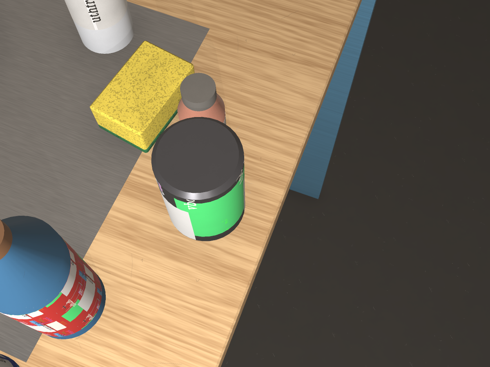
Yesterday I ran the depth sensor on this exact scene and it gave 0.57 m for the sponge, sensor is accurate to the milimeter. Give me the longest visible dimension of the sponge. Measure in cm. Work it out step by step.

Depth: about 57.0 cm (as stated)
Opposite edges: (114, 135), (174, 55)
Size in the image = sqrt((174 - 114)^2 + (135 - 55)^2) = 100 px
Focal length: about 570 px
True size = depth * size in the image / focal length = 57.0 * 100 / 570 = 10.0 cm
